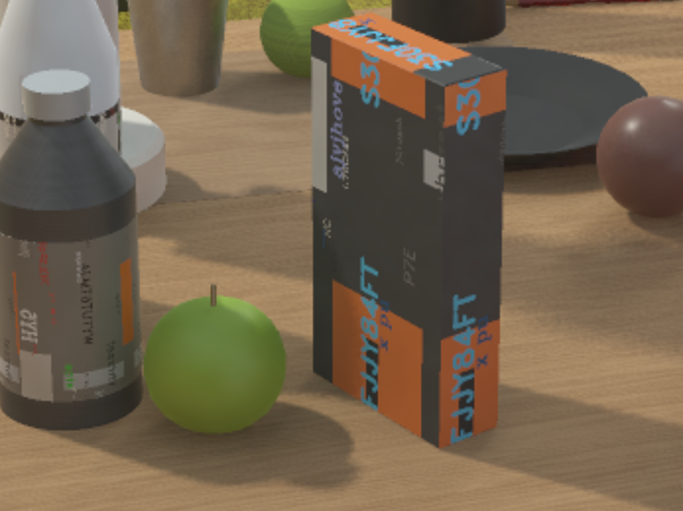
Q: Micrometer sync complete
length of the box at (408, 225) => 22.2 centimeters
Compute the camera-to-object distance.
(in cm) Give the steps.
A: Physical size ~ 22.2 cm (your figure)
Opposite edges: (408, 28), (408, 429)
Apparent size = 429 - 28 = 401 px
Focal length ~ 2450 px
Distance = focal length * physical size / apparent size = 2450 * 22.2 / 401 = 135.6 cm
